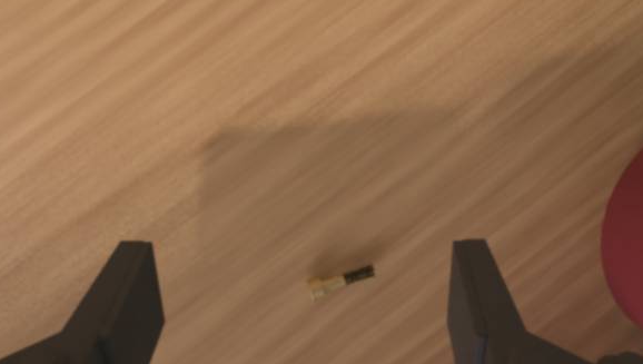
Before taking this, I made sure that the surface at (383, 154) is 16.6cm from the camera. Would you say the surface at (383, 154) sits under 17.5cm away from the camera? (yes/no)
Yes.
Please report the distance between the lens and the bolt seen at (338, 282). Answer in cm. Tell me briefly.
16.6cm.
